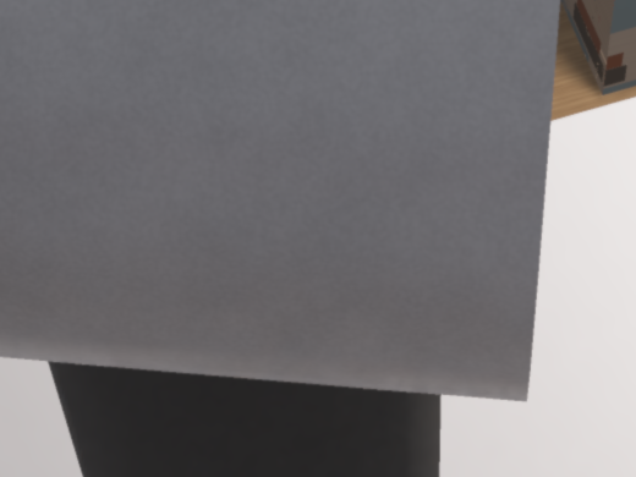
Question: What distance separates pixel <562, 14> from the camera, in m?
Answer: 2.165

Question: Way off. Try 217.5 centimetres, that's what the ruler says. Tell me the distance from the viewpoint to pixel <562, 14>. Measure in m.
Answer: 2.175

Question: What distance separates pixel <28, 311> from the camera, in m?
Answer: 0.316

